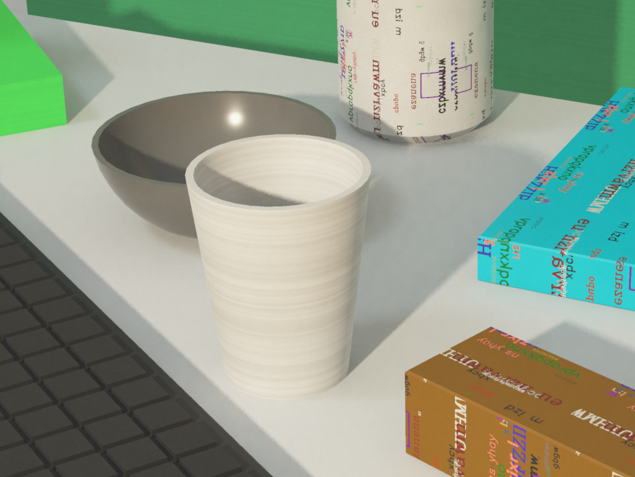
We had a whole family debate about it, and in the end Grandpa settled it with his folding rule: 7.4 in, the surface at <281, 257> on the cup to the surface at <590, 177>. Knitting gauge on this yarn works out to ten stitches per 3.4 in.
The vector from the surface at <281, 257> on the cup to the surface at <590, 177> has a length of 7.4 in.
